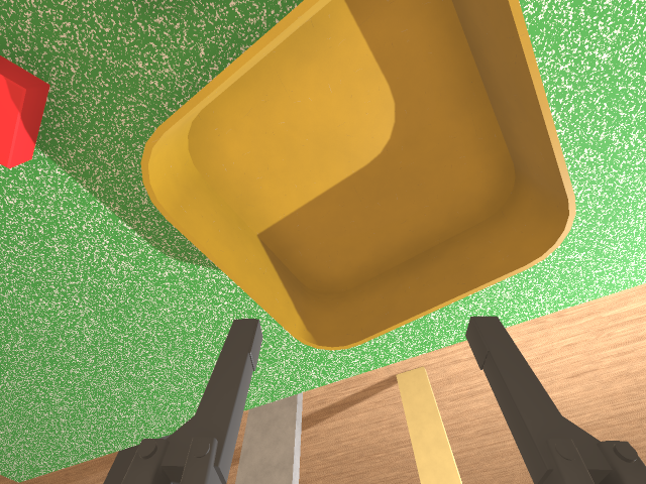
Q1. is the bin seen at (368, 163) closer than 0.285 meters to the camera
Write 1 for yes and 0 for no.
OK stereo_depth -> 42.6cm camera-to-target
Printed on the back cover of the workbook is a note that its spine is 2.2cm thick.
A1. 0.

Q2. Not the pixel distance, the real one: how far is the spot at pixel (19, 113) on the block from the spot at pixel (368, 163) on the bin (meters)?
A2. Approx. 0.402 meters.

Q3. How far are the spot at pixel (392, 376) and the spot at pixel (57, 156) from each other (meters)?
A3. Approx. 2.16 meters.

